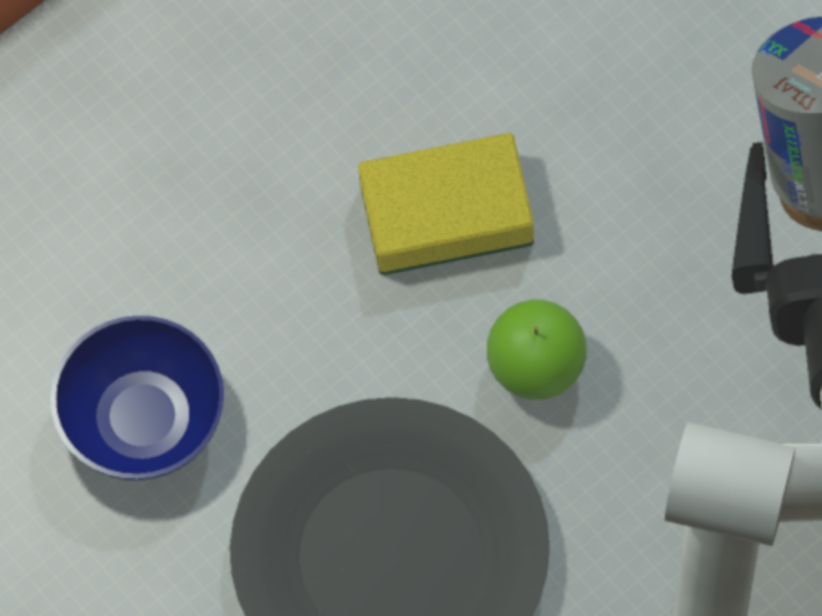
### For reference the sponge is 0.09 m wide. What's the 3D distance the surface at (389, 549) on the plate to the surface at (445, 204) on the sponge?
About 0.2 m

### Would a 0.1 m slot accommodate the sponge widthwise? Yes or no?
Yes

